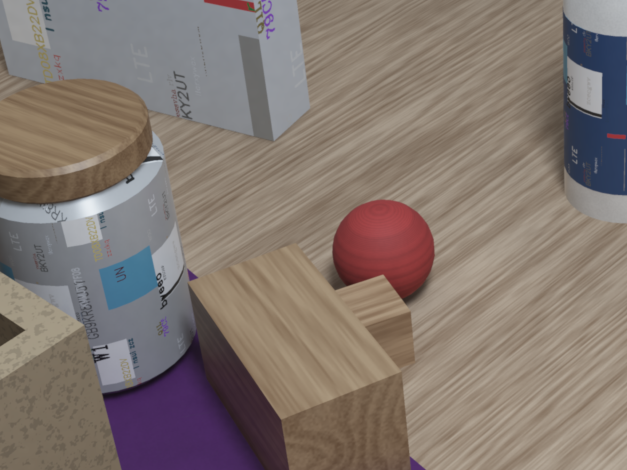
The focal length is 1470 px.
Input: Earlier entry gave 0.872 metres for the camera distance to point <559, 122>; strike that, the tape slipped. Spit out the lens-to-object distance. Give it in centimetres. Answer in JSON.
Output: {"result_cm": 71.8}
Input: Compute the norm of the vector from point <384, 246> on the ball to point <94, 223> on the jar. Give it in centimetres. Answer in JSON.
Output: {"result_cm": 12.2}
